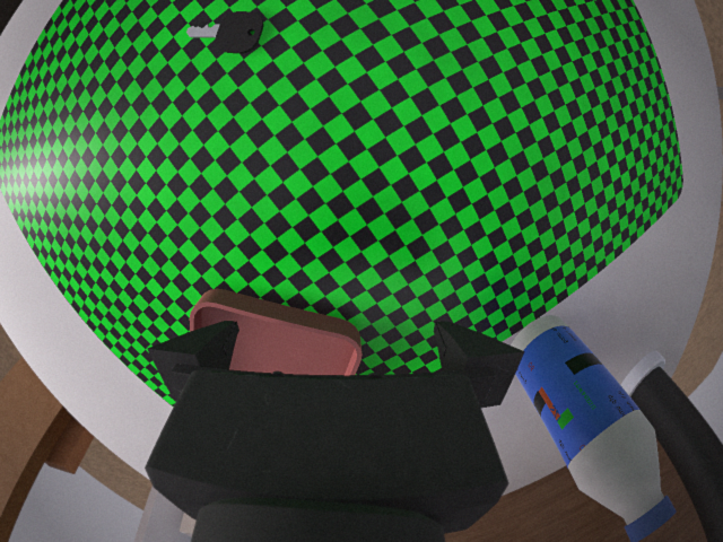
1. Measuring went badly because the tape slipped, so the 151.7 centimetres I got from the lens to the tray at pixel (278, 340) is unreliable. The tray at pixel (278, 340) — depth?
around 18.5 centimetres
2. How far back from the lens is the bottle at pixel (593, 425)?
around 11.1 centimetres
